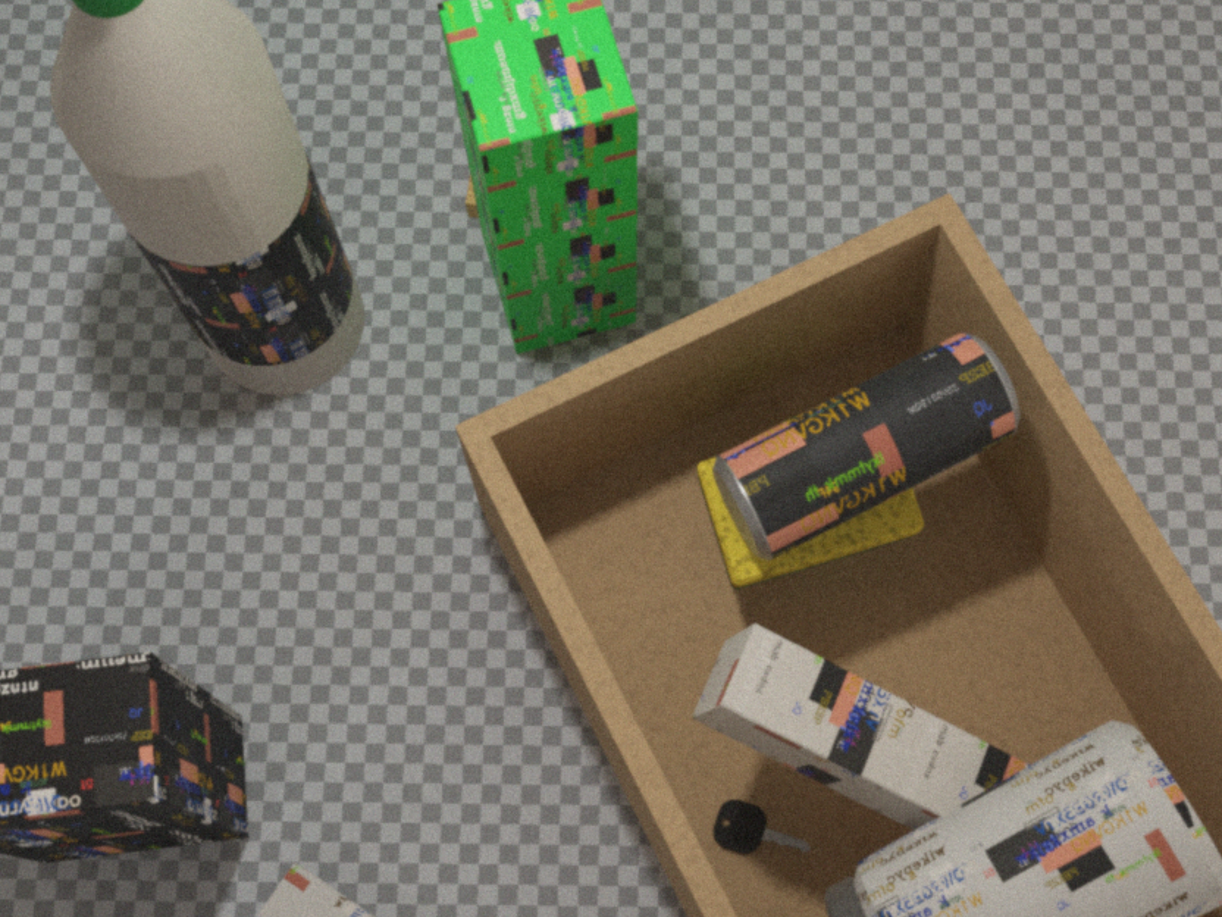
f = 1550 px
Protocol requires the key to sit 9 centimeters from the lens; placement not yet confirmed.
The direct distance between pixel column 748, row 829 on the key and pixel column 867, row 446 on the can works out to 20.9 centimeters.
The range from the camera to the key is 77.2 centimeters.
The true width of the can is 5.2 centimeters.
